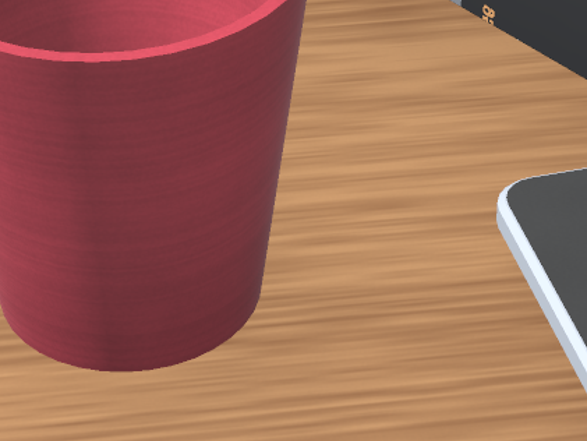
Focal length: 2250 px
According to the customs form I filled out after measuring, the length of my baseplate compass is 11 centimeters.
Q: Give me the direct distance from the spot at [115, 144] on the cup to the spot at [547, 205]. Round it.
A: About 12 centimeters.
